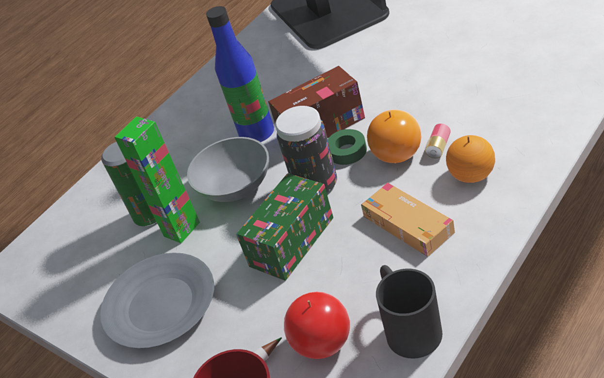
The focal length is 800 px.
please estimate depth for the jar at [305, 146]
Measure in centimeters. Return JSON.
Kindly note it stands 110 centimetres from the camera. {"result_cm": 110}
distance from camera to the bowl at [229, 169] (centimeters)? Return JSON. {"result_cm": 125.4}
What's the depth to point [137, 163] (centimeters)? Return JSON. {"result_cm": 106.6}
